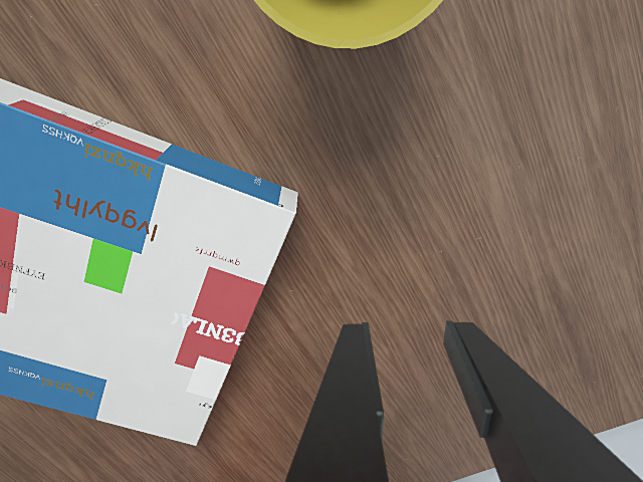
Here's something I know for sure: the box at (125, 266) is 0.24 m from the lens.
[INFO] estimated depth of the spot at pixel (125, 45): 0.217 m
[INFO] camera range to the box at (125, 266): 0.24 m
